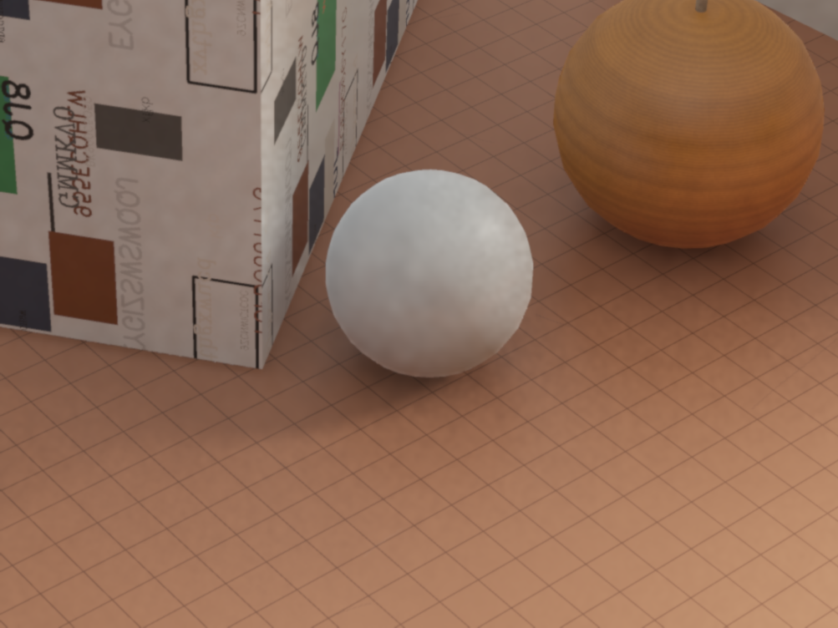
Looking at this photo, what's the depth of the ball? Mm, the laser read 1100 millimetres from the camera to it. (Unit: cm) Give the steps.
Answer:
Distance from the camera ≈ 110.0 cm (given)
Answer: 110.0 cm
